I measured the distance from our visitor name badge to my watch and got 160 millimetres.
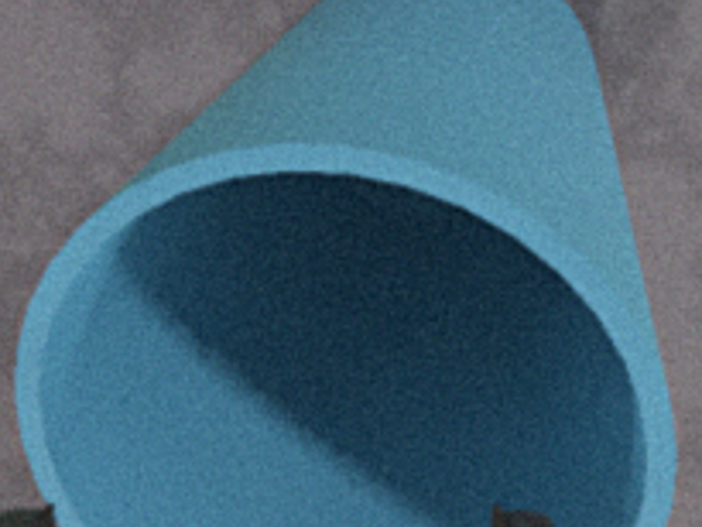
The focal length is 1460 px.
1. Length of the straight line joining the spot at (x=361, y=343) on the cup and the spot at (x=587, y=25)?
66 millimetres
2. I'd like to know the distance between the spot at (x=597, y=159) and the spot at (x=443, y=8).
34 millimetres
